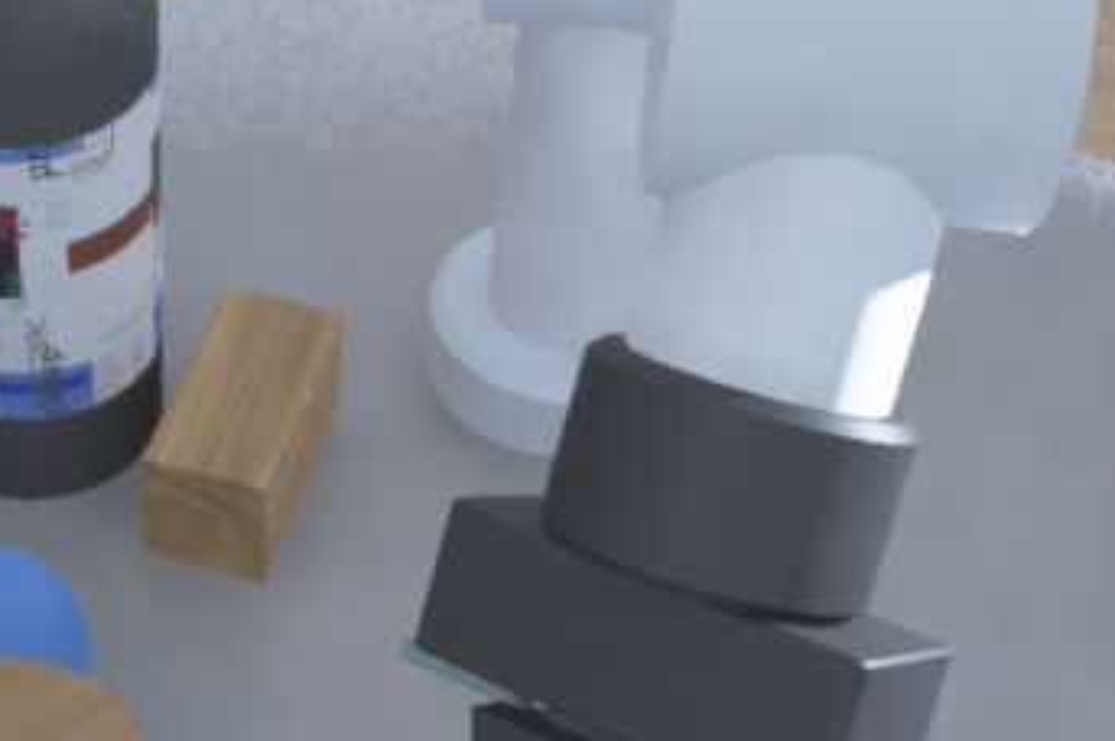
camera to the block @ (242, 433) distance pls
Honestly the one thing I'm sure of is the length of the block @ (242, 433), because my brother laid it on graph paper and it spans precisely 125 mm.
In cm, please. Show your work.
Actual span ≈ 12.5 cm (as stated)
Edges: (187, 561), (294, 303)
Apparent span = sqrt((294 - 187)^2 + (561 - 303)^2) = 279 px
Focal length ≈ 2490 px
Depth = focal length * actual span / apparent span = 2490 * 12.5 / 279 = 111.6 cm
